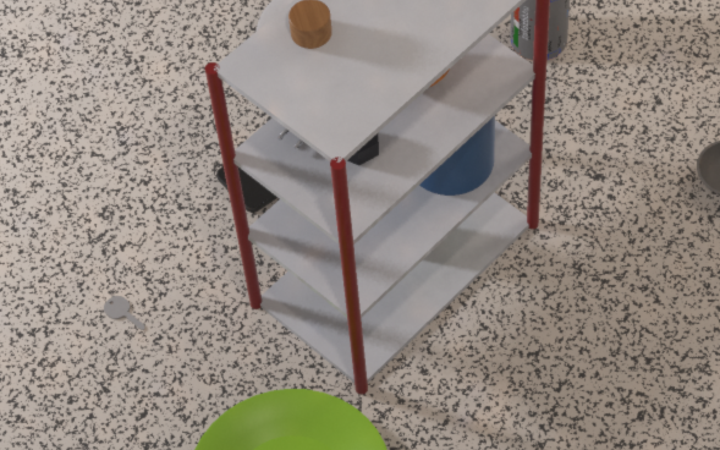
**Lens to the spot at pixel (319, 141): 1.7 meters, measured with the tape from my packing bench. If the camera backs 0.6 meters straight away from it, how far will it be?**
2.3 meters.

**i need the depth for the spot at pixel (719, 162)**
Approx. 2.16 meters.

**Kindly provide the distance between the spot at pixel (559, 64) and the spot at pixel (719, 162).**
Approx. 0.23 meters.

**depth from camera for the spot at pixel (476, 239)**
Approx. 2.12 meters.

